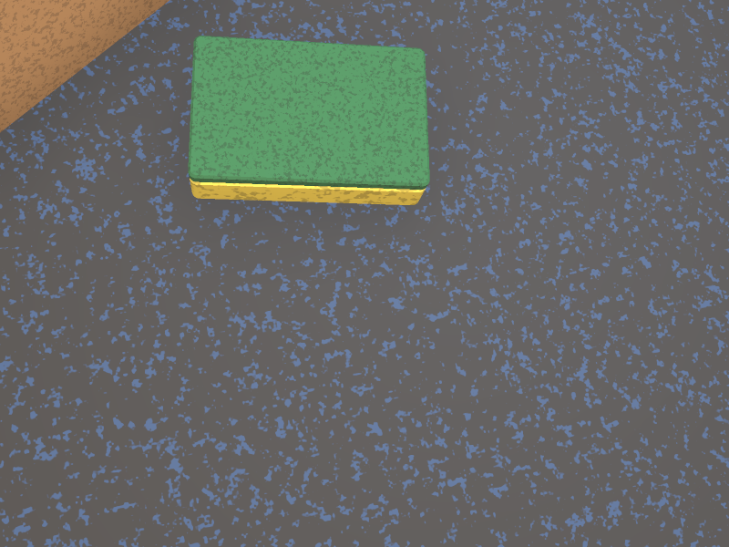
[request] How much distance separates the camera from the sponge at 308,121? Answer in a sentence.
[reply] The depth is 34 cm.
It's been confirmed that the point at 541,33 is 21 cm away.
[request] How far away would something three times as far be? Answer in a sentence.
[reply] It works out to 63 cm.
